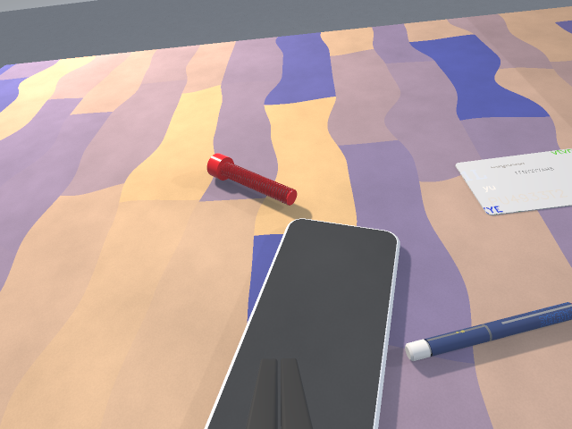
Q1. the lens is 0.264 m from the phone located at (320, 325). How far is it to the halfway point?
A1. 0.132 m

